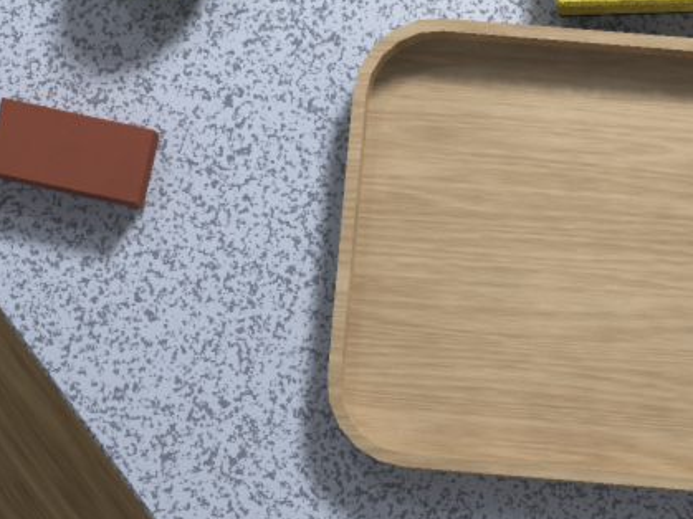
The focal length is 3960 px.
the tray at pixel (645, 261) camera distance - 6.5 feet
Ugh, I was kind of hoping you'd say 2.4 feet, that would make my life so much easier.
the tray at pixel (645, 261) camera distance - 6.5 feet
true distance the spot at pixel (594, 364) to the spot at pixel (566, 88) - 0.5 feet
